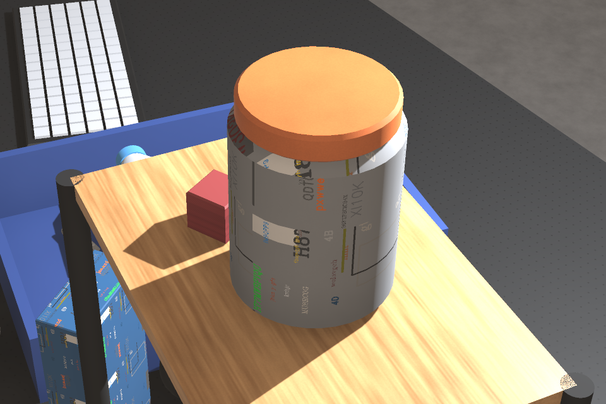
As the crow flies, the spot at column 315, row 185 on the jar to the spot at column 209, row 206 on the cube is 0.12 meters.
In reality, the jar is 0.08 meters wide.
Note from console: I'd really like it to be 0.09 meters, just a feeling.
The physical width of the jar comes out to 0.08 meters.
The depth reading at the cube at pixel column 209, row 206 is 0.65 meters.
